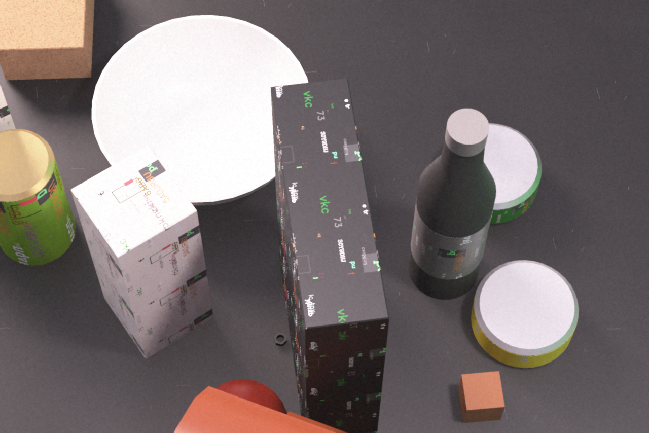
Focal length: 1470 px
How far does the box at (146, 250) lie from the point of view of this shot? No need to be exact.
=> 106 cm.
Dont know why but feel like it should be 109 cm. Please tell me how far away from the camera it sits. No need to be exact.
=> 106 cm.
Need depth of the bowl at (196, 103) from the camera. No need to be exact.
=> 132 cm.
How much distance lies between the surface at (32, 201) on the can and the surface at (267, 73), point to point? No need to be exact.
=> 26 cm.
